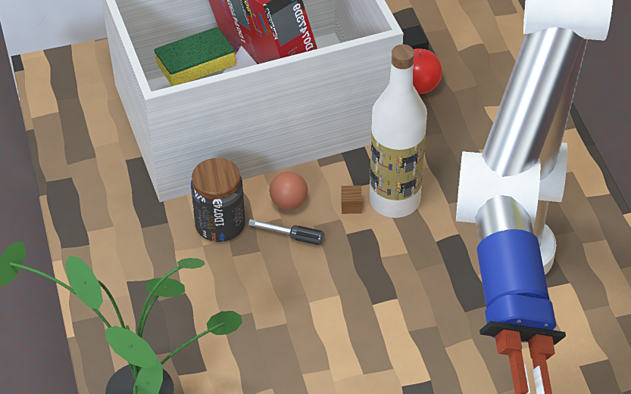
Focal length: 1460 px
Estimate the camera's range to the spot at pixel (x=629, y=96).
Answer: The spot at pixel (x=629, y=96) has a depth from the camera of 3.18m.
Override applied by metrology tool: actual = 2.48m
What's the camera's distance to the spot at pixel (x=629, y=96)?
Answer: The z-distance from the camera to the spot at pixel (x=629, y=96) is 2.48m.
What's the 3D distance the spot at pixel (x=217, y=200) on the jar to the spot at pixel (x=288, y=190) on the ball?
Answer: Going straight from the spot at pixel (x=217, y=200) on the jar to the spot at pixel (x=288, y=190) on the ball covers 0.1m.
